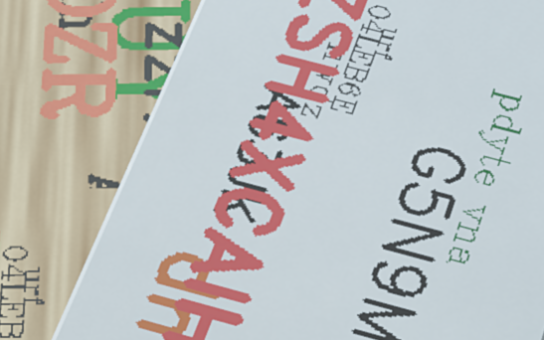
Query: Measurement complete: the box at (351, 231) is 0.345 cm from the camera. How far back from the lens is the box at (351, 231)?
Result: I think there's been a mix-up: it looks like 0.345 metres, not 0.345 cm.
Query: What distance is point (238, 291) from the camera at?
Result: around 0.338 metres
